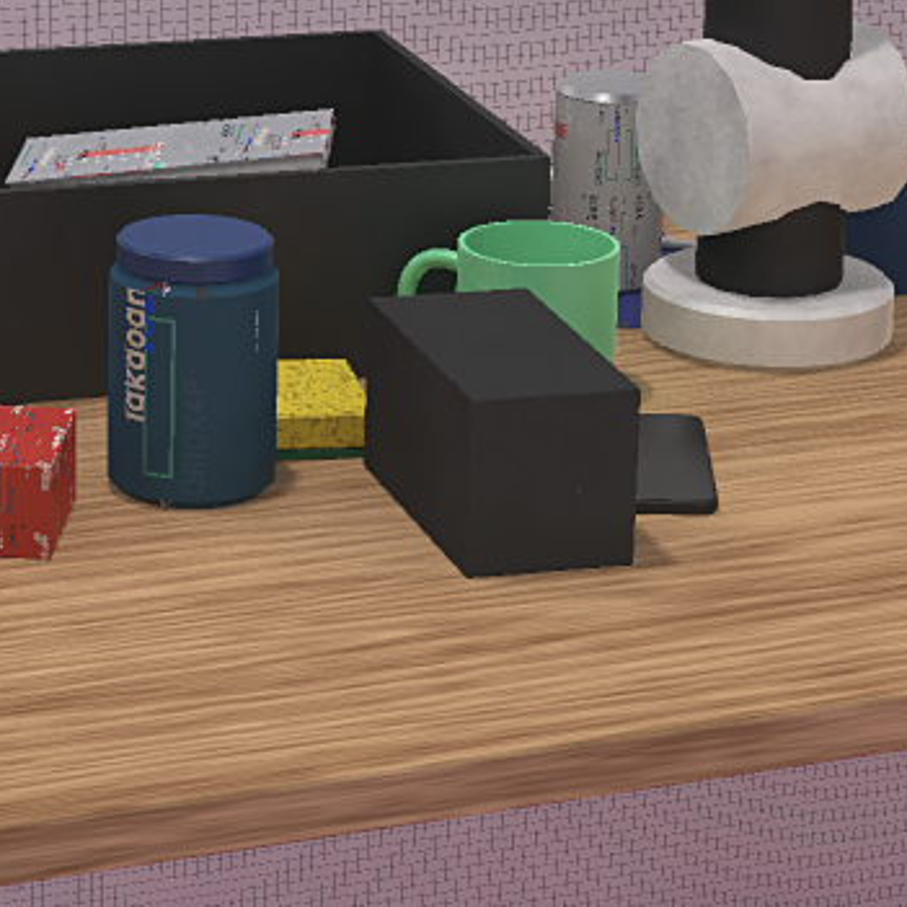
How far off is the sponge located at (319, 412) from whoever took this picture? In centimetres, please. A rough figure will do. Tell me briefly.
Roughly 256 centimetres from the viewpoint.
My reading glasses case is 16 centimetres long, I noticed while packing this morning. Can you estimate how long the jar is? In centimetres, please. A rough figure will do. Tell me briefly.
Estimated 15 centimetres.
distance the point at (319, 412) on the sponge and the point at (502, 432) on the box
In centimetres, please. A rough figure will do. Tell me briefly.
Around 20 centimetres.
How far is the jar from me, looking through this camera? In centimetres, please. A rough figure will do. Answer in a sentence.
Its depth is about 246 centimetres.
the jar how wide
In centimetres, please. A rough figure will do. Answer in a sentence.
That'd be about 9 centimetres.
